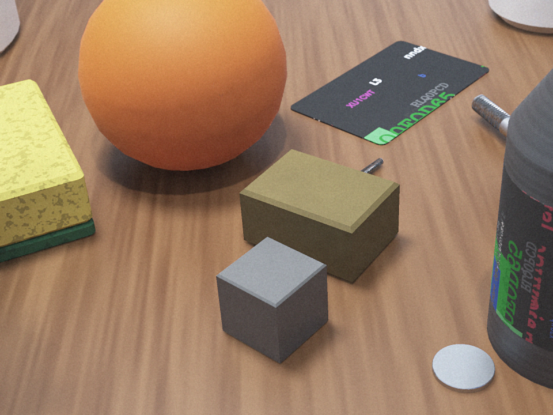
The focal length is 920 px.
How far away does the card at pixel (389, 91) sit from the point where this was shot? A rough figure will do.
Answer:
17 inches
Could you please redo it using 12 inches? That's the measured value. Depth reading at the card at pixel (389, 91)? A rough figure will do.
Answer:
12 inches
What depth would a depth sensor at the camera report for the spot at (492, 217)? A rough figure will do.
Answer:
10 inches
